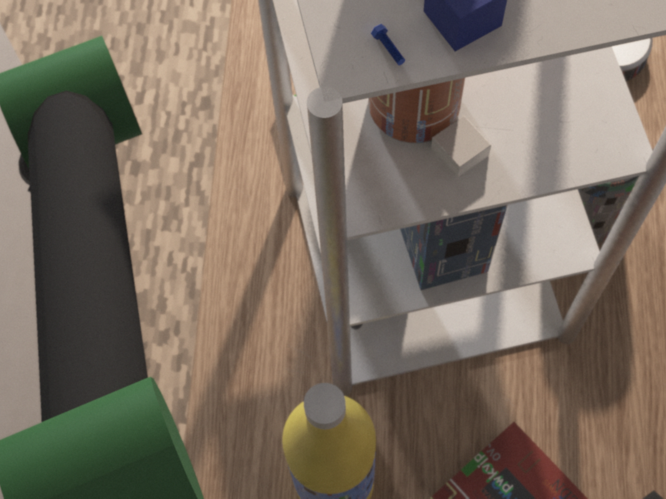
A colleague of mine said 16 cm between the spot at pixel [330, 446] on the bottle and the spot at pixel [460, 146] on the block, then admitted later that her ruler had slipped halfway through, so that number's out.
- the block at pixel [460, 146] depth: 74.8 cm
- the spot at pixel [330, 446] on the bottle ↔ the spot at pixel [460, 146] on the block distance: 25.3 cm
